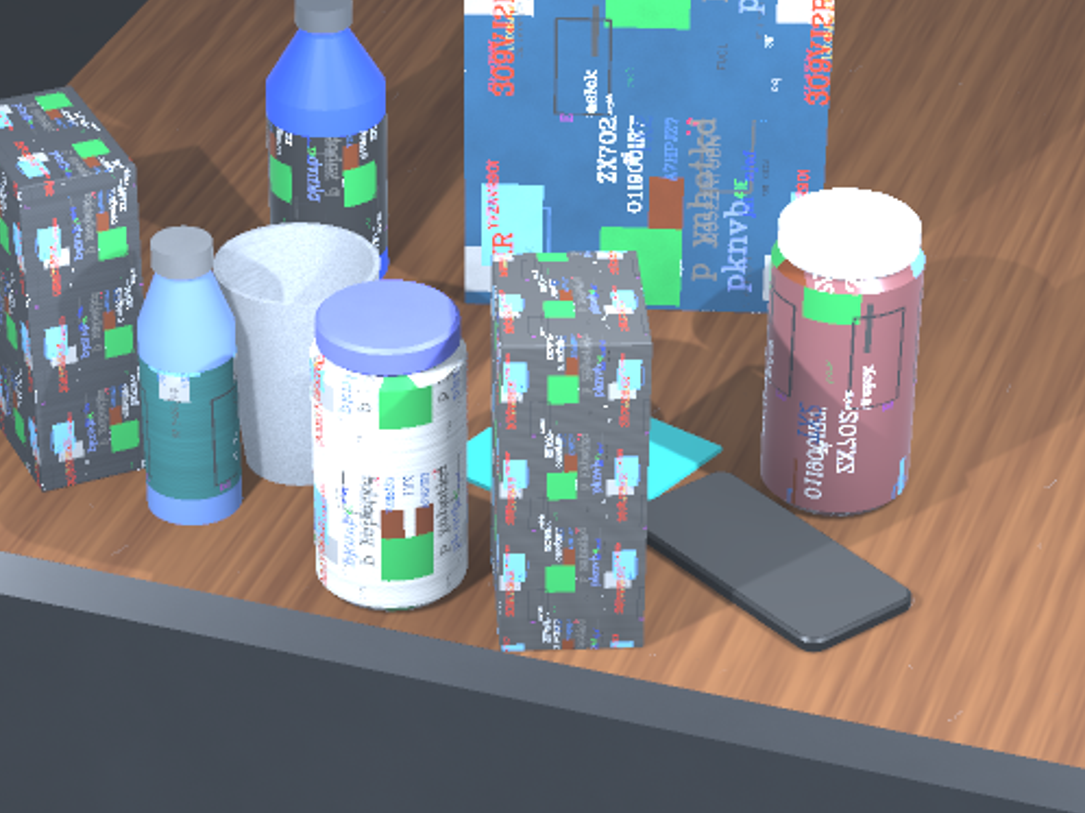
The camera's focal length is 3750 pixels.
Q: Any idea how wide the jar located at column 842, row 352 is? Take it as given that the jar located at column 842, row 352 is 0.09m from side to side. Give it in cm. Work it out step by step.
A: Physical size = 9.0 cm (given)
Answer: 9.0 cm
